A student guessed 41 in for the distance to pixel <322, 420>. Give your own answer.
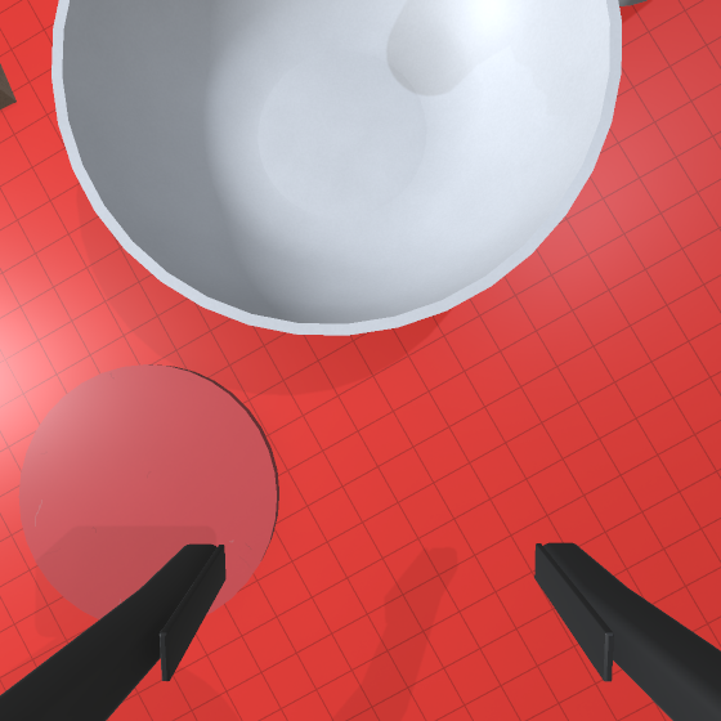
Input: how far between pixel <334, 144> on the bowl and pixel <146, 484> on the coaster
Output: Looks like 5.5 in.
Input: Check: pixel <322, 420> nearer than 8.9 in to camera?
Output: Yes.
